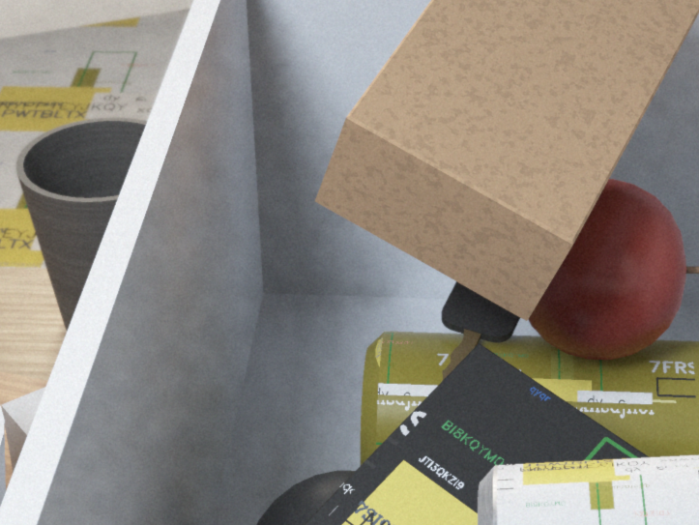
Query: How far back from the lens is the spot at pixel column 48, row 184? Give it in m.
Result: 0.698 m.
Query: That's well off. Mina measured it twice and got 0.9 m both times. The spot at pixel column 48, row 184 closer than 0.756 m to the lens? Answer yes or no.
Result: No.
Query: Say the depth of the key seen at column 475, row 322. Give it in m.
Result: 0.751 m.
